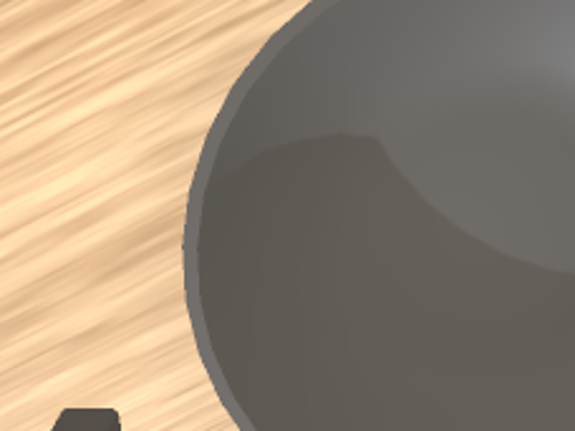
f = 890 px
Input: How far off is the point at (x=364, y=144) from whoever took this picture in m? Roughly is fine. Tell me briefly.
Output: Seen from the camera, the point at (x=364, y=144) lies at a depth of 0.2 meters.
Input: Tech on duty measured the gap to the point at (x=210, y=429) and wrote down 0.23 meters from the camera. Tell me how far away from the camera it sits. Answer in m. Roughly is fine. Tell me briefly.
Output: Relative to the camera, the point at (x=210, y=429) sits at a depth of 0.23 meters.
